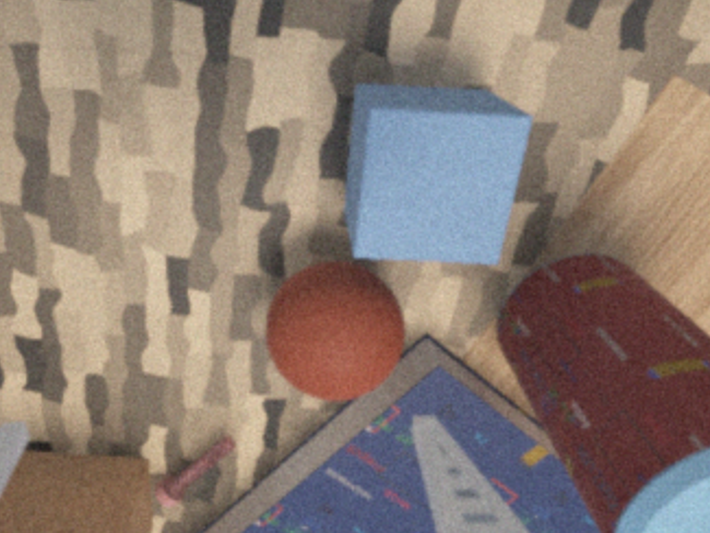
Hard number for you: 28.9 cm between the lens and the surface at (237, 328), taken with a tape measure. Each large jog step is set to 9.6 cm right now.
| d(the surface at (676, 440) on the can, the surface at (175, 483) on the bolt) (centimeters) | 24.7 |
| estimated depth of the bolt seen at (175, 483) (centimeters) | 31.6 |
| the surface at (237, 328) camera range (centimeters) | 28.9 |
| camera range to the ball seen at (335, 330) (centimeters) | 22.8 |
